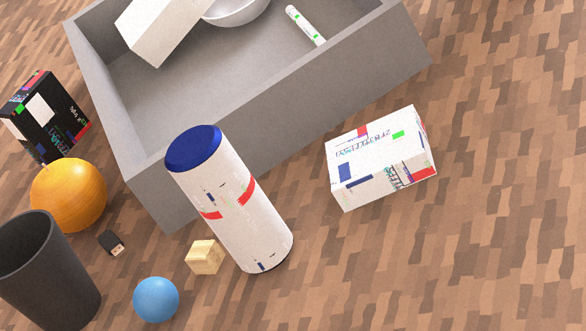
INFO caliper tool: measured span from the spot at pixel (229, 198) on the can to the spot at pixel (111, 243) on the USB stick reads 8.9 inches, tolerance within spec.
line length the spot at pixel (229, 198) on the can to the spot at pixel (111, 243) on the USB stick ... 8.9 inches
